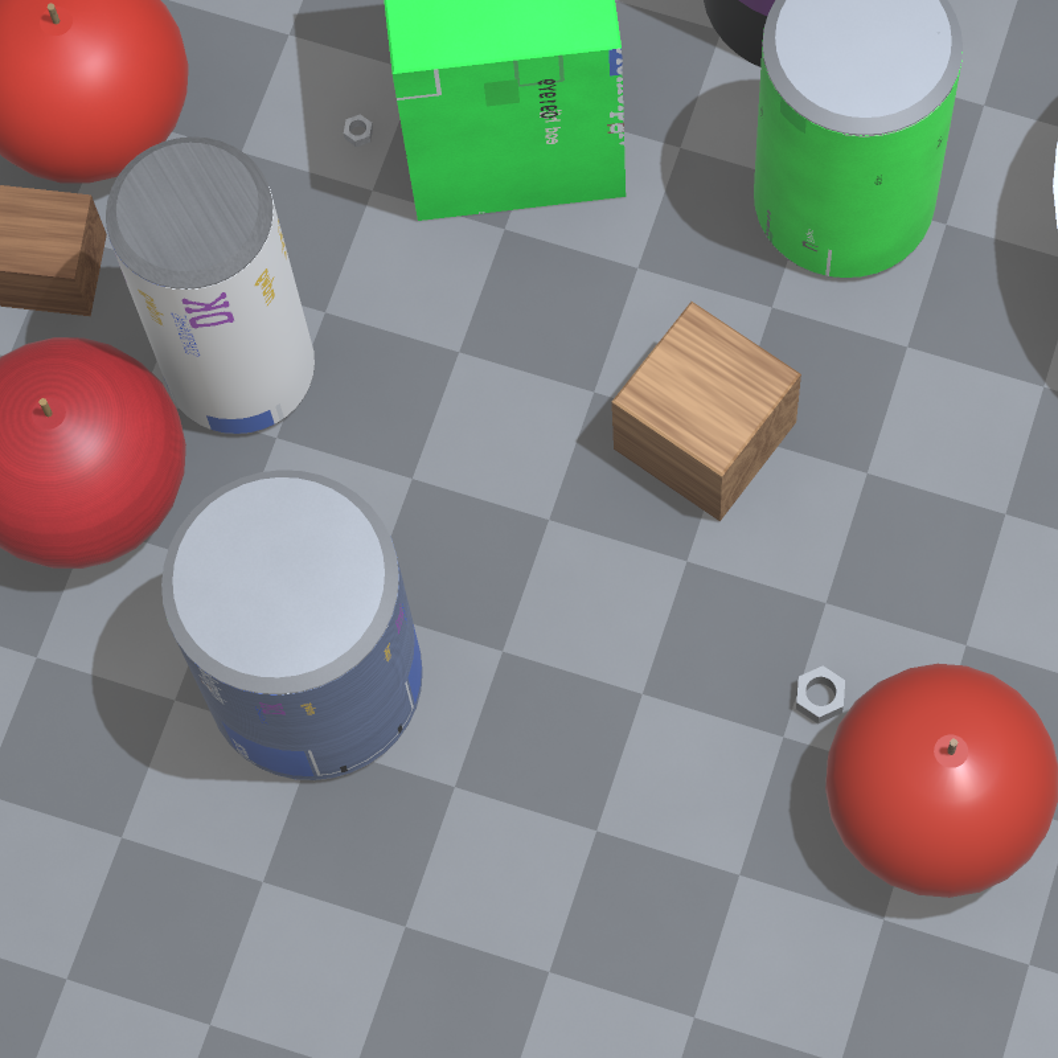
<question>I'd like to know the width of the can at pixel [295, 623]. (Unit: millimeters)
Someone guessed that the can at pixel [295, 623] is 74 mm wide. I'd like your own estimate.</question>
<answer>about 71 mm</answer>
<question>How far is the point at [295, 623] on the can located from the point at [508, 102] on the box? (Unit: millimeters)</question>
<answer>about 205 mm</answer>
